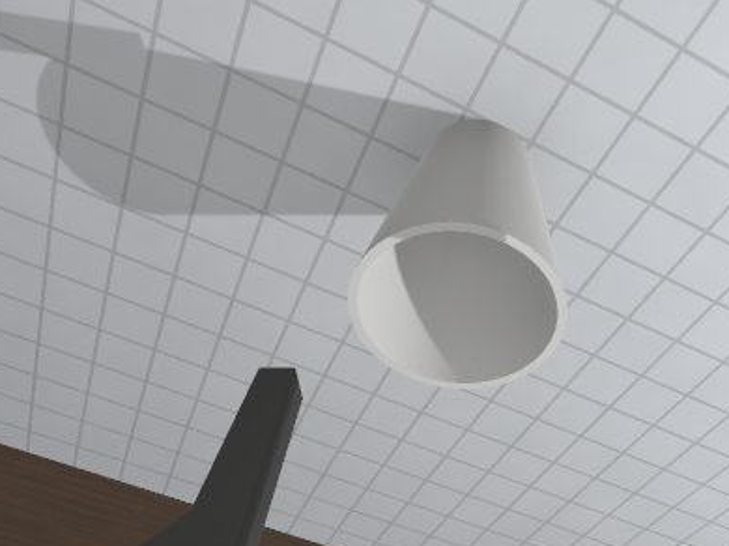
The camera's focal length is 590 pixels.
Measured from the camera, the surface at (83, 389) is 418 mm away.
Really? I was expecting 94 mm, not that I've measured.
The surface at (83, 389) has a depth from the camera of 418 mm.
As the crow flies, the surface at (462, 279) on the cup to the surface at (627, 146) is 92 mm.
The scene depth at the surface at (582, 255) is 271 mm.
